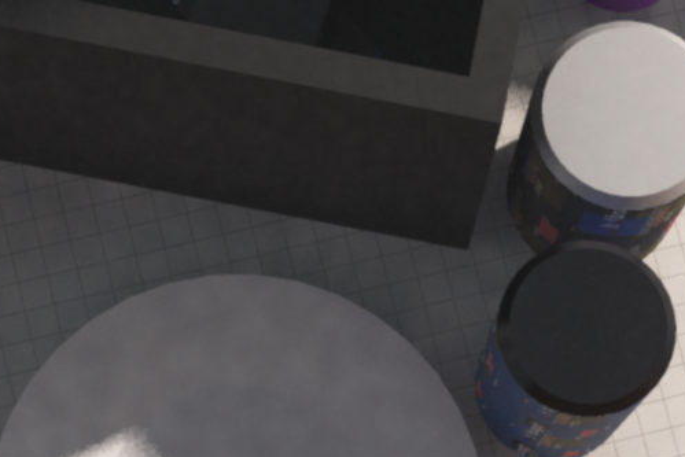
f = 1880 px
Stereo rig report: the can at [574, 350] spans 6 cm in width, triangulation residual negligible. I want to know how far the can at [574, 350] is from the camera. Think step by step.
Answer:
Physical span ≈ 6.0 cm (given)
Edge pixels: (505, 290), (635, 409)
Apparent span = √((635 - 505)² + (409 - 290)²) = 176 px
Distance from the camera = focal length × physical span / apparent span = 1880 × 6.0 / 176 = 64.1 cm
